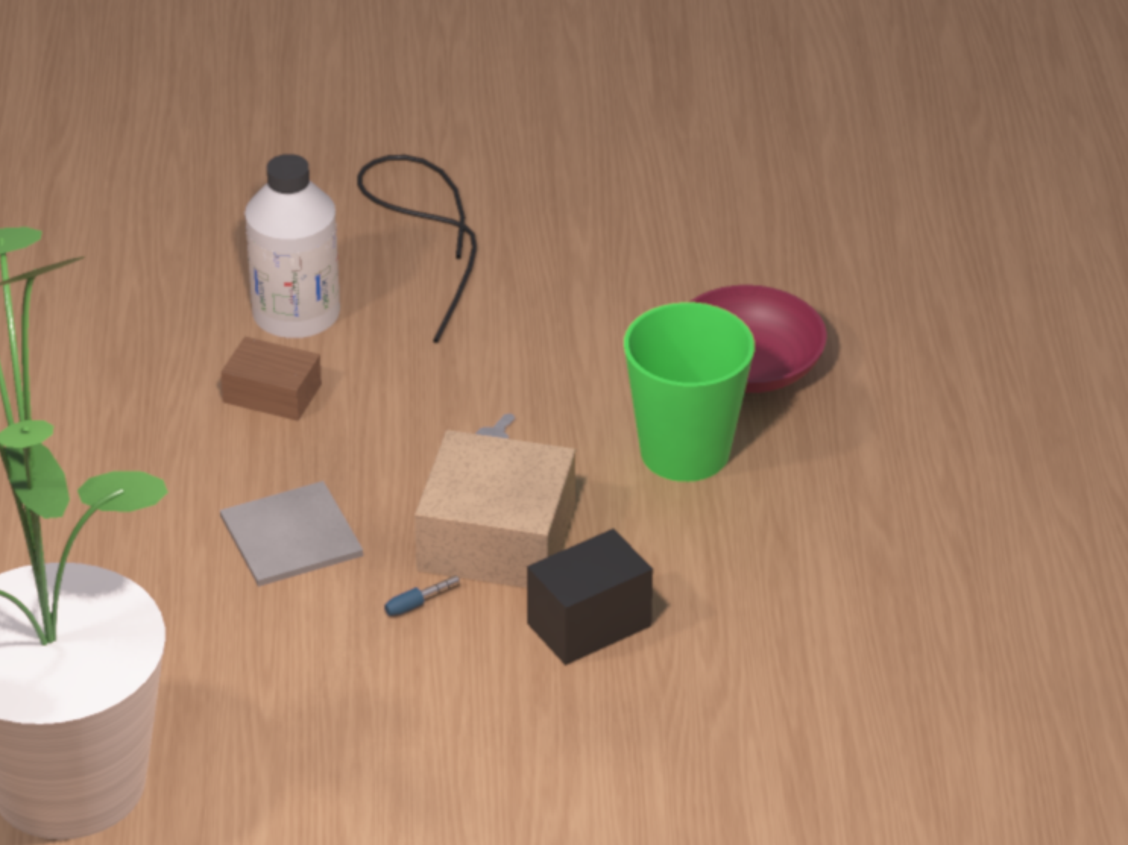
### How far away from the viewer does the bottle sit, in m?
2.45 m or so.

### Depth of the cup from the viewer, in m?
Roughly 2.31 m from the viewpoint.

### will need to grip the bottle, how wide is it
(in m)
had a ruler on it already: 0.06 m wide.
0.06 m wide.

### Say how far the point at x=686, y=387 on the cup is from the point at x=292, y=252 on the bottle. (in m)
0.31 m

